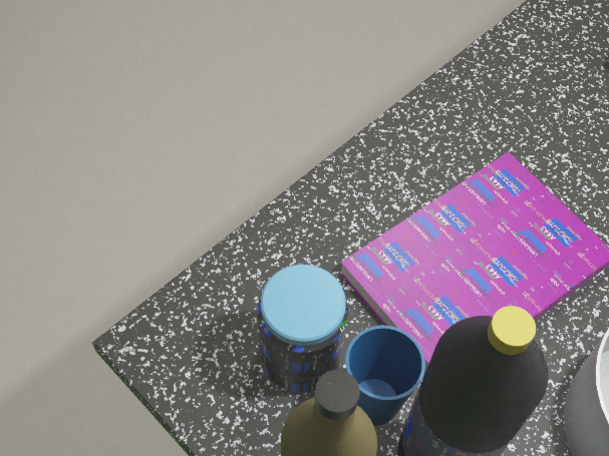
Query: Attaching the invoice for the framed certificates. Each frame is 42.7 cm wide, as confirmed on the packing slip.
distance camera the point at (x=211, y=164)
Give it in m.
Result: ~2.035 meters
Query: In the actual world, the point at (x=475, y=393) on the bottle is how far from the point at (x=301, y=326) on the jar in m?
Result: ~0.202 meters
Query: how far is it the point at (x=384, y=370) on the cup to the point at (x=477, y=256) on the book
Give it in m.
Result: ~0.172 meters
